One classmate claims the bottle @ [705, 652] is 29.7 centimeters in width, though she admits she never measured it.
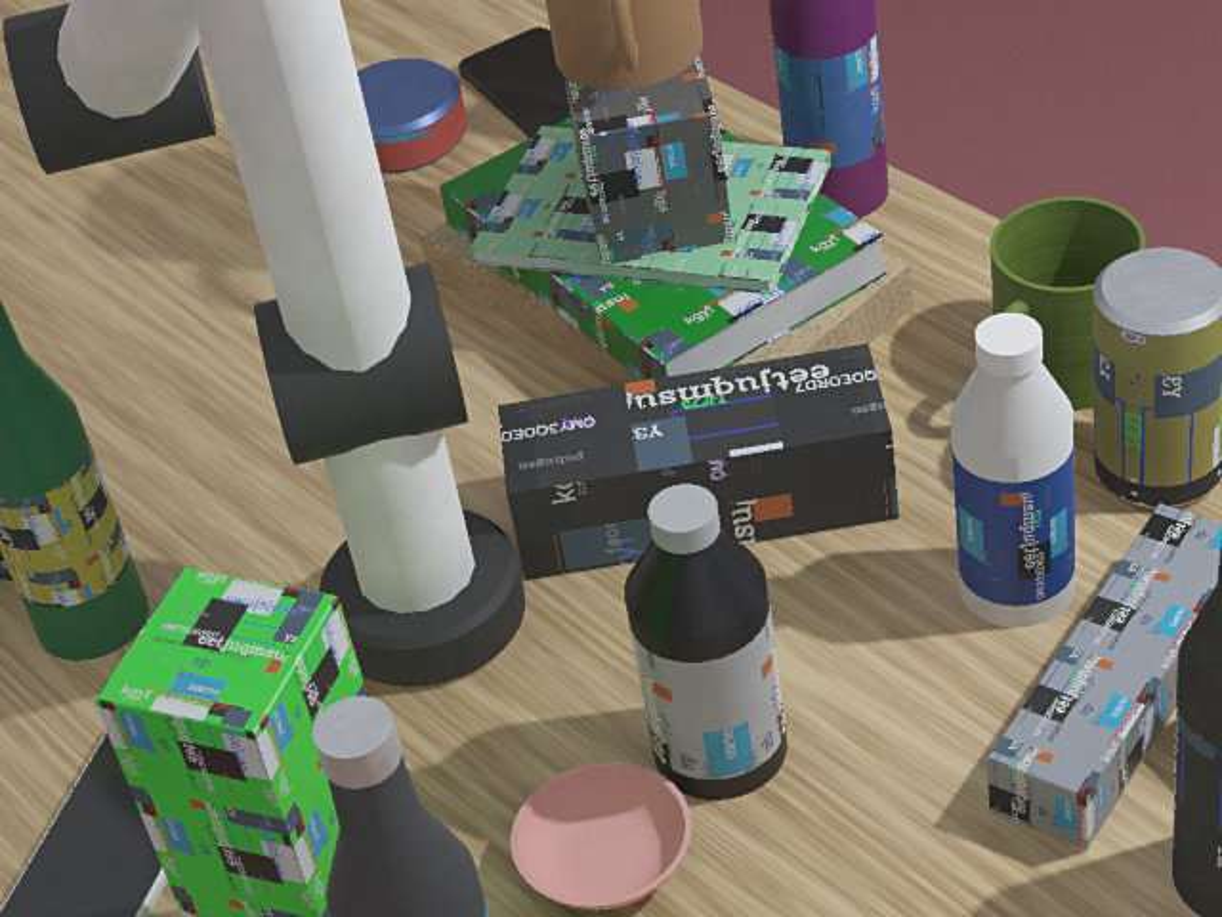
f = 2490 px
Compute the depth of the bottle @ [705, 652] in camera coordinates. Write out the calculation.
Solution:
Actual size ≈ 6.2 cm
Edges: (633, 651), (772, 633)
Size in pixels = √((772 − 633)² + (651 − 633)²) = 140 px
Depth = focal length × actual size ÷ size in pixels = 2490 × 6.2 ÷ 140 = 110.3 cm
